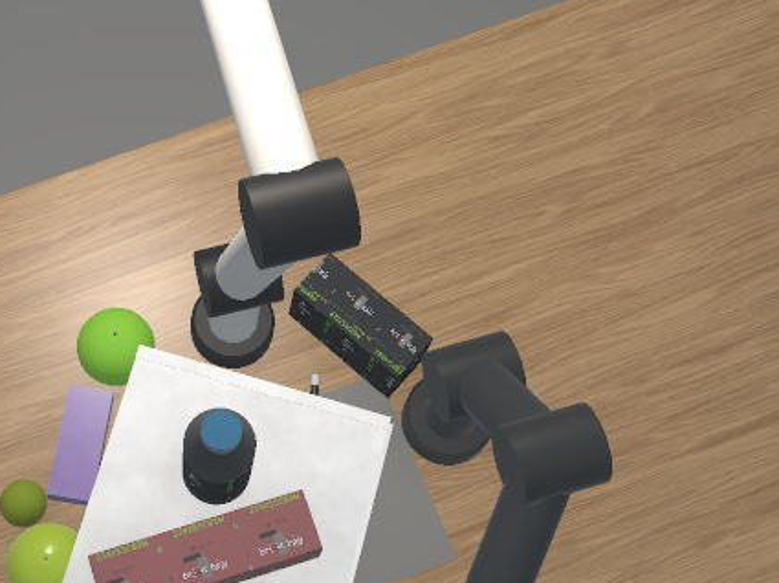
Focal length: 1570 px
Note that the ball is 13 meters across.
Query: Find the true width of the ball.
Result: I think there's been a mix-up: it looks like 0.045 meters, not 13 meters.
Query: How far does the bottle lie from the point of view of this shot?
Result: 1.171 meters
